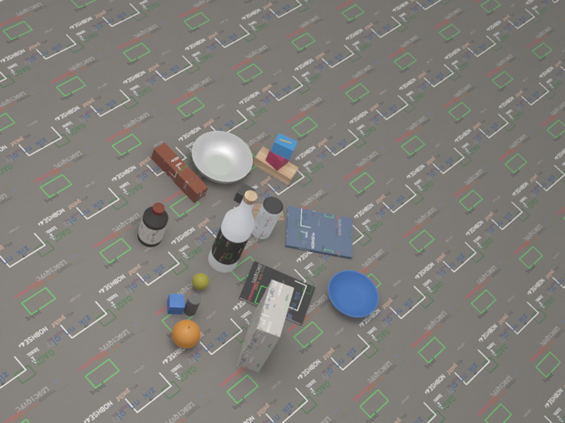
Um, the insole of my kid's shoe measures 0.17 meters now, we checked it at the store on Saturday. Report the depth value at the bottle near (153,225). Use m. ~2.47 meters.
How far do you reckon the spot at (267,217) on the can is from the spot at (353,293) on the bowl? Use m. ~0.31 meters.
